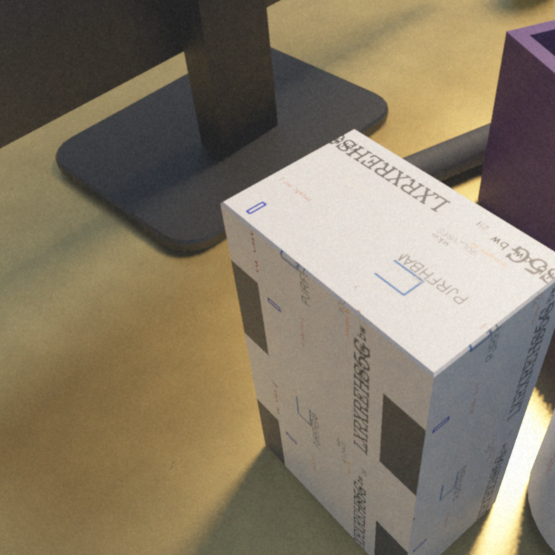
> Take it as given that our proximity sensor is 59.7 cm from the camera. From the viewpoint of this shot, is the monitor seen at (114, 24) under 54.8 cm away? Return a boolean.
true
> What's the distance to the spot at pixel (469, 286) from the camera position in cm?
20.6 cm
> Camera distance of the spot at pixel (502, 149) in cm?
43 cm
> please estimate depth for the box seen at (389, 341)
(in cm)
19.5 cm
